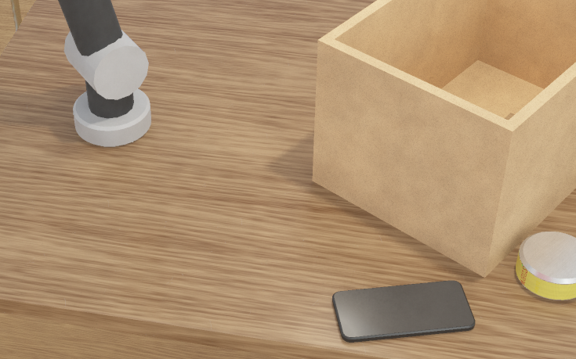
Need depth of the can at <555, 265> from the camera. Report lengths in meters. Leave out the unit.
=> 1.27
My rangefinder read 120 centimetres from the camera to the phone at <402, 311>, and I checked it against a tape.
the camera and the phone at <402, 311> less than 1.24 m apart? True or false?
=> true
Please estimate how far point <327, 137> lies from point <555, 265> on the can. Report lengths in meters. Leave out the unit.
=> 0.3
